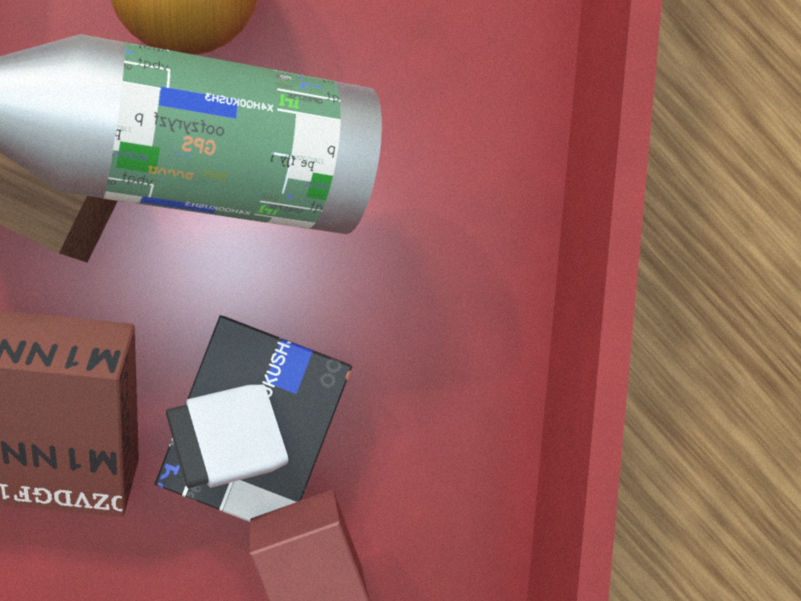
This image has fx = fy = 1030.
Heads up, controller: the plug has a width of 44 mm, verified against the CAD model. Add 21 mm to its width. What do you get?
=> Going by the figure you gave, it's 65 mm.
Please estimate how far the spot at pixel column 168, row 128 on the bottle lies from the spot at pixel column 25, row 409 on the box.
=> I get 132 mm.
